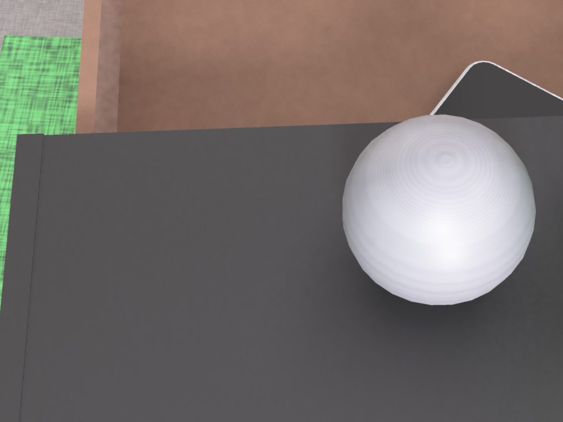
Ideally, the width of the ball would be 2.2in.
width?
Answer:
It measures about 2.5in.
